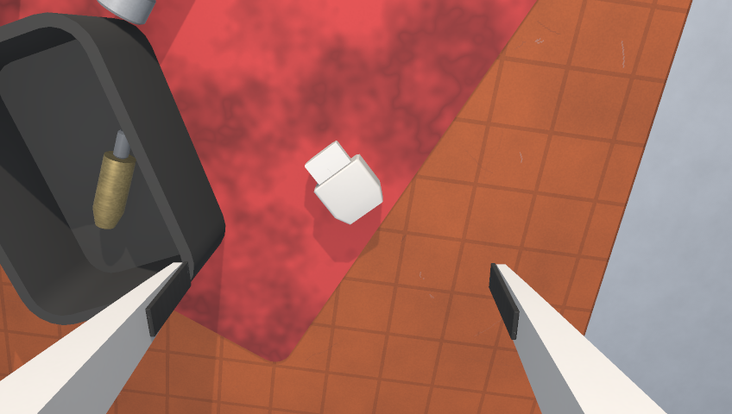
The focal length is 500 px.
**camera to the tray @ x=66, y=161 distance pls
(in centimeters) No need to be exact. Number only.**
20

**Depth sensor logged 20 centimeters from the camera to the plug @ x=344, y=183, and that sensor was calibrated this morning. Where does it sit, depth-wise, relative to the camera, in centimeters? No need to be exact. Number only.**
20

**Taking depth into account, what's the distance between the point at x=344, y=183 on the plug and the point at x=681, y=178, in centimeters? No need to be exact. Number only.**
87

